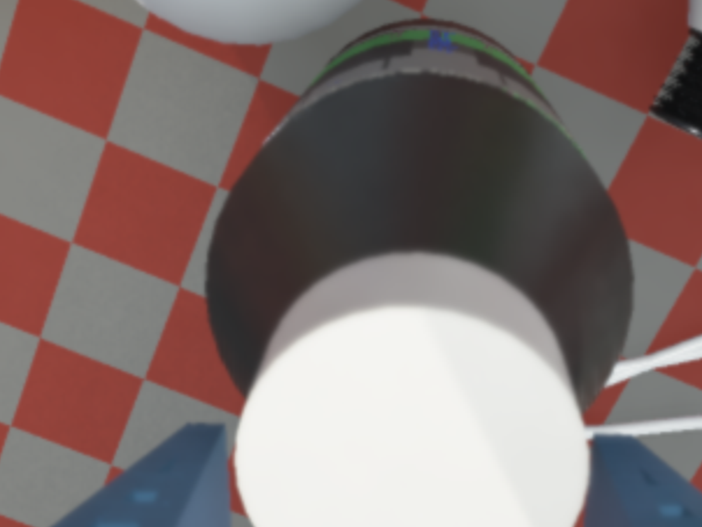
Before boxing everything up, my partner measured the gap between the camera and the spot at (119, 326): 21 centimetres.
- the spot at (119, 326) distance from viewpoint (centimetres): 21
